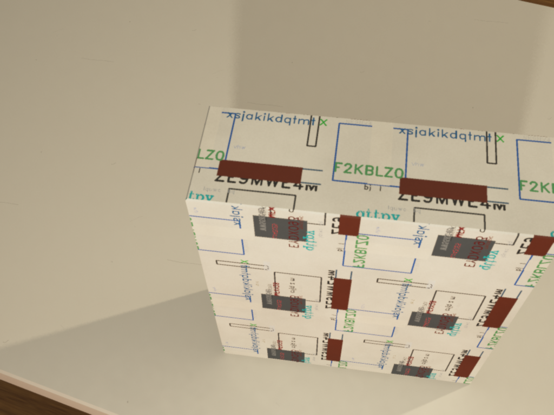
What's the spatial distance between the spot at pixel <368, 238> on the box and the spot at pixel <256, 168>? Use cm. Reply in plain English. ~6.5 cm
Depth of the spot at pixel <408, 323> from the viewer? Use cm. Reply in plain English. 41.9 cm or so.
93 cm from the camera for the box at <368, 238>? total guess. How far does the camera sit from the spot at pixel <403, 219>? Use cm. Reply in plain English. 32.5 cm from the camera.
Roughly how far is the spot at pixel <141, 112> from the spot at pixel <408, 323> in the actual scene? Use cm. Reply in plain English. Roughly 33.8 cm in a straight line.
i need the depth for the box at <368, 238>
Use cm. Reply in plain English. Roughly 34.1 cm from the viewpoint.
